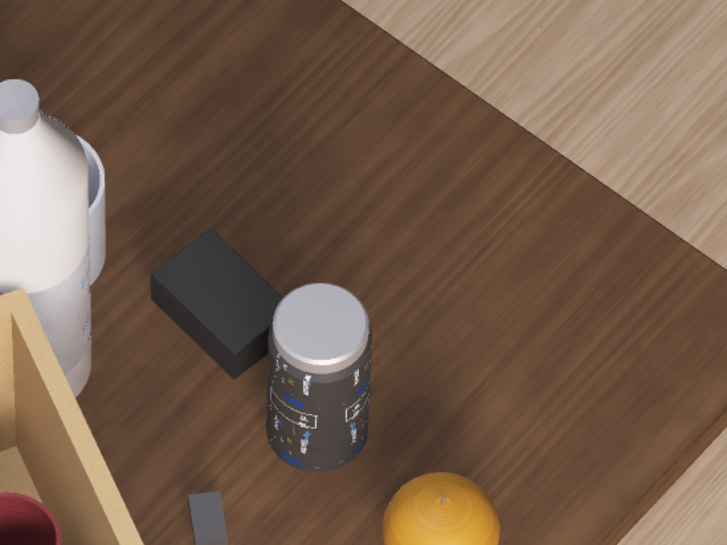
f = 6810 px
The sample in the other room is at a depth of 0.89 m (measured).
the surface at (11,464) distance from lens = 4.38 m
